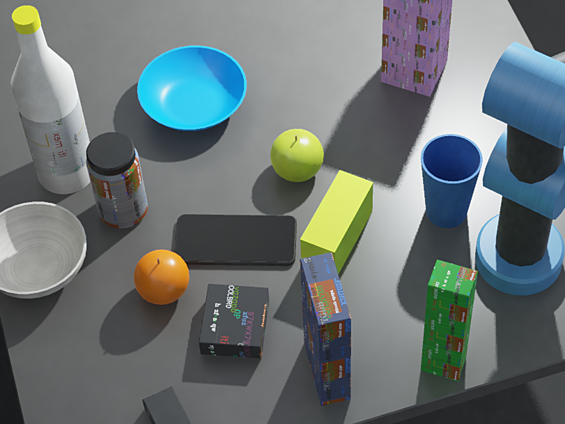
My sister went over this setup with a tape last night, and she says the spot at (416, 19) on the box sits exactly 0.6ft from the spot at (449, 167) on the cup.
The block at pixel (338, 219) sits 5.4ft from the camera.
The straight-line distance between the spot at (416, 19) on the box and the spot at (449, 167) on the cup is 0.6ft.
